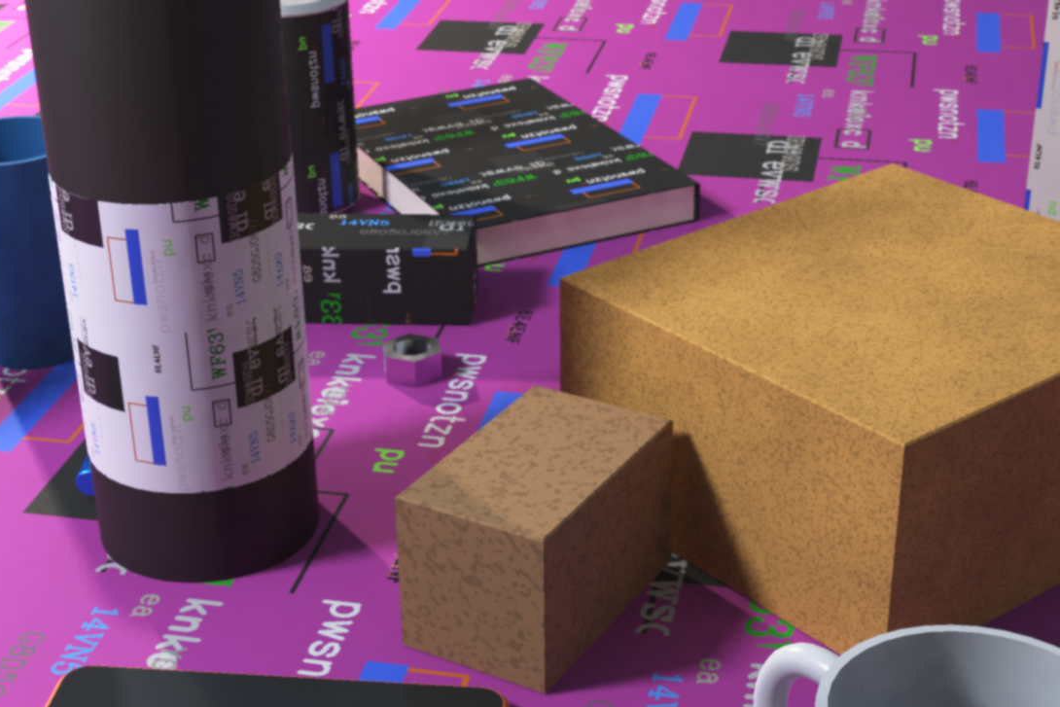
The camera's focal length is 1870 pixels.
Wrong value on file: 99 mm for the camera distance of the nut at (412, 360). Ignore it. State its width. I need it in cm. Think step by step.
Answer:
Depth ~ 85.0 cm
Edge pixels: (384, 362), (441, 359)
Span in the image = sqrt((441 - 384)**2 + (362 - 359)**2) = 57 px
Physical span = depth * span in the image / focal length = 85.0 * 57 / 1870 = 2.6 cm
